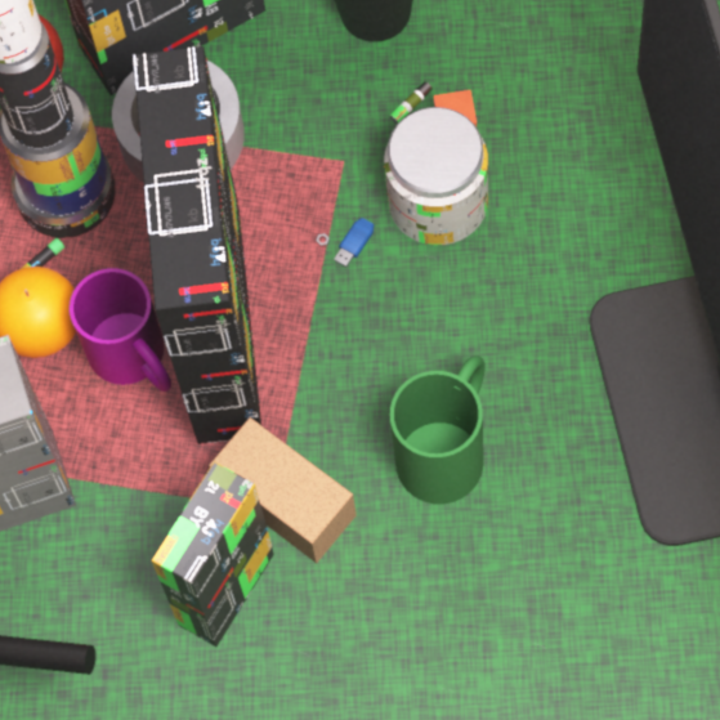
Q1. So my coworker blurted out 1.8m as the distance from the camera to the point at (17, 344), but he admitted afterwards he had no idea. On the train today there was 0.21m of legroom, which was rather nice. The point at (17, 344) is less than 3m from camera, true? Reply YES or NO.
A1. YES

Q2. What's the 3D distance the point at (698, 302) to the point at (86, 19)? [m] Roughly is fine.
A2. roughly 0.6m

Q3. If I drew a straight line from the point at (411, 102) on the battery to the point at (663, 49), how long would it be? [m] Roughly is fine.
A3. Around 0.3m.

